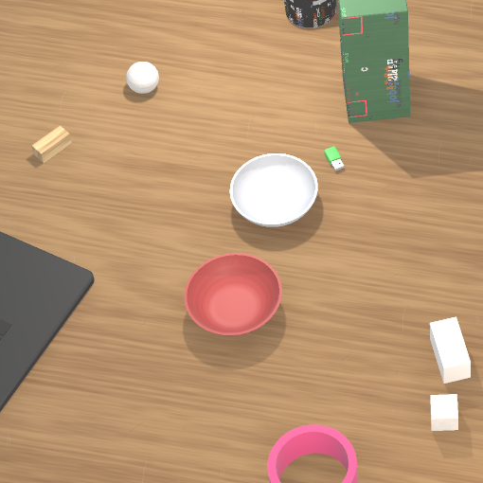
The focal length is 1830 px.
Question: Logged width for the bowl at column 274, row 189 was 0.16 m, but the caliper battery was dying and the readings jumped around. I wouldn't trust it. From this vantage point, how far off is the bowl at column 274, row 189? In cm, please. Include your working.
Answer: True size ~ 10.1 cm
Opposite edges: (230, 190), (316, 190)
Size in the image = 316 - 230 = 86 px
Distance = focal length * true size / size in the image = 1830 * 10.1 / 86 = 214.9 cm
